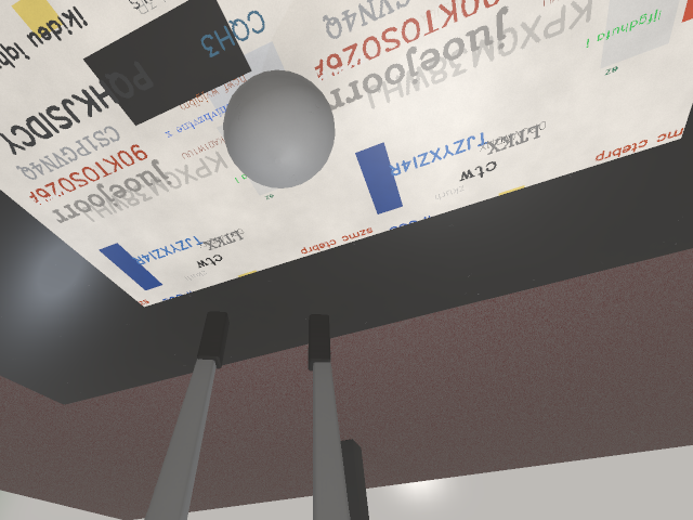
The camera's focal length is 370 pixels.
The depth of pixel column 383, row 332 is 1.944 metres.
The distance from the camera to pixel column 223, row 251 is 0.334 metres.
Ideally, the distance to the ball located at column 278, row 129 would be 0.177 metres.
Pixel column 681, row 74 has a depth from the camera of 0.264 metres.
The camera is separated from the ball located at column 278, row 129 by 0.192 metres.
